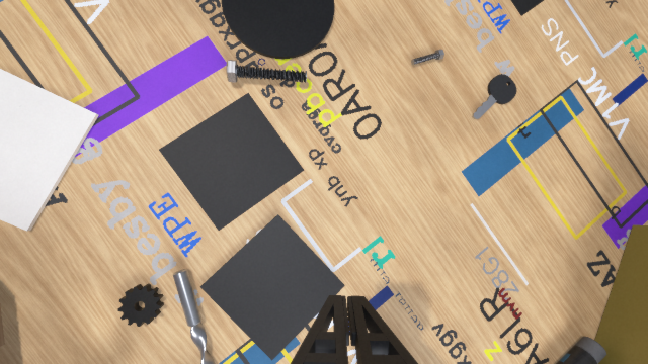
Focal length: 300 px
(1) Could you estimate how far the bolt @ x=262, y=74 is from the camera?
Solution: I'd say 23.9cm.
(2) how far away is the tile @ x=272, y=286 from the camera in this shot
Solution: About 23.5cm.
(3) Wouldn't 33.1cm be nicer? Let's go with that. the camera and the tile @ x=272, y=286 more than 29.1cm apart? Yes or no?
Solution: No.
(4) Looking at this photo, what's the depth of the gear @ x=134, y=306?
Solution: About 21.6cm.
